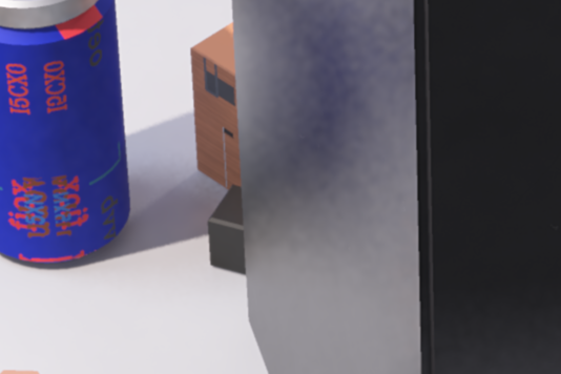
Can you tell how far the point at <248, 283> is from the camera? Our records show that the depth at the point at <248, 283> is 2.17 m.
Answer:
2.17 m.
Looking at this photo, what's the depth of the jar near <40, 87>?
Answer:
2.15 m.
